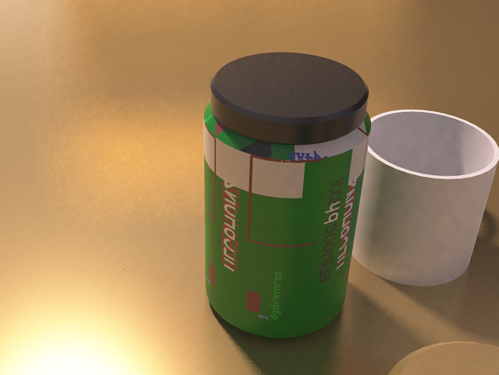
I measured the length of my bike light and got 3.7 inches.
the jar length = 6.4 inches
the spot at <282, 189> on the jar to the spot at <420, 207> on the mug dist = 4.5 inches
